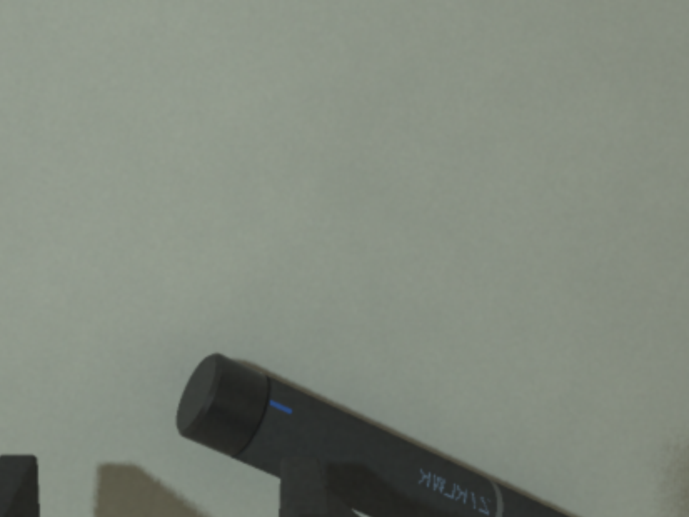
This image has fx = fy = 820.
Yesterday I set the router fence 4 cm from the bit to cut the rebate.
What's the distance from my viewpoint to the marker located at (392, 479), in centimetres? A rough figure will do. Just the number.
17

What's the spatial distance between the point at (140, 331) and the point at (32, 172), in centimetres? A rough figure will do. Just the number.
4

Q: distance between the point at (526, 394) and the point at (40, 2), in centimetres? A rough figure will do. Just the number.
14

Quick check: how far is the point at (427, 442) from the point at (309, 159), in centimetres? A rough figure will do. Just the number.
7

